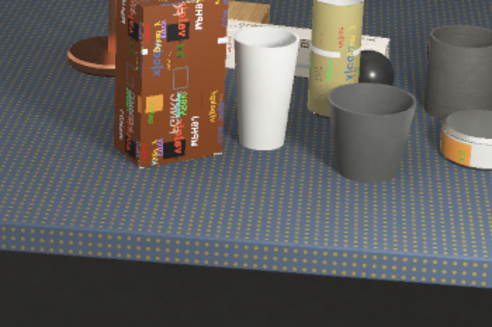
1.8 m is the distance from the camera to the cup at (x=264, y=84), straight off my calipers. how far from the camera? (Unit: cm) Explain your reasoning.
Depth = 180.0 cm, as given
No estimate is needed, so the answer is 180.0 cm.
